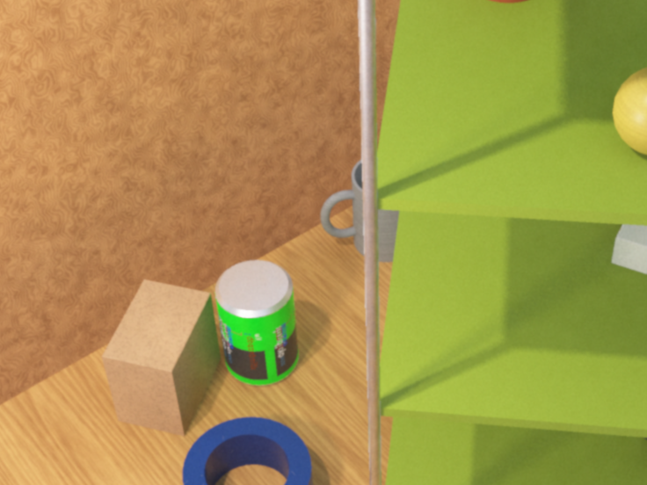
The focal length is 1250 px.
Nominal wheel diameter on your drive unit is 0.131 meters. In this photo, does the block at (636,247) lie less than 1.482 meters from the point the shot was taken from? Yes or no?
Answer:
Yes.
